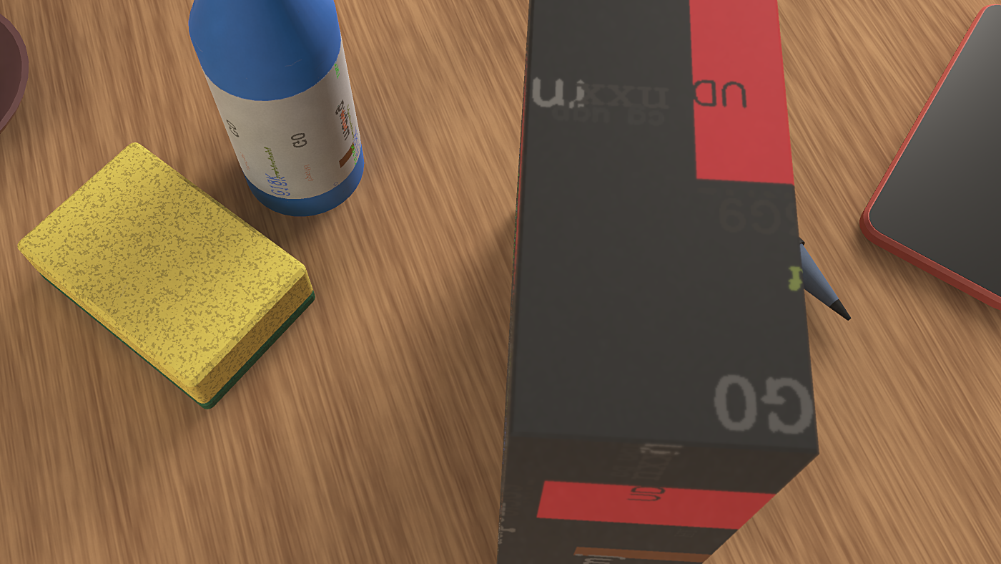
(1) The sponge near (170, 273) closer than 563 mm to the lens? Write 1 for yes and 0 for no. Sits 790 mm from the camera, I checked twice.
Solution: 0
